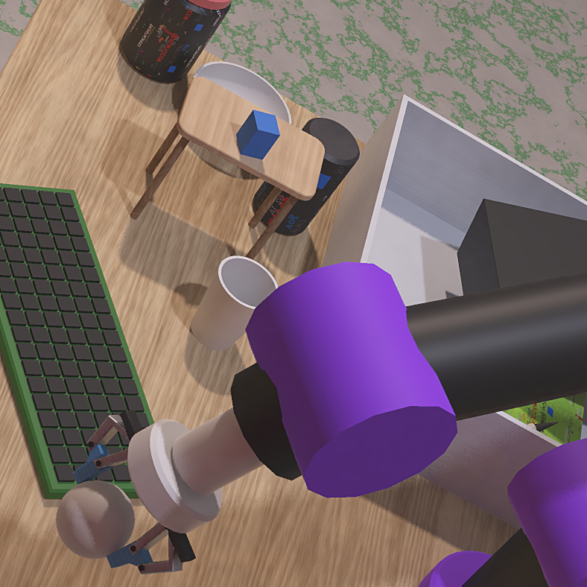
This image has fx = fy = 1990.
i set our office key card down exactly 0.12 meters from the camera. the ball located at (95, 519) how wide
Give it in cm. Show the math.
Distance from the camera ≈ 142.0 cm
Edge pixels: (61, 538), (129, 499)
Apparent span = sqrt((129 - 61)^2 + (538 - 499)^2) = 78 px
Actual span = distance from the camera * apparent span / focal length = 142.0 * 78 / 1990 = 5.6 cm
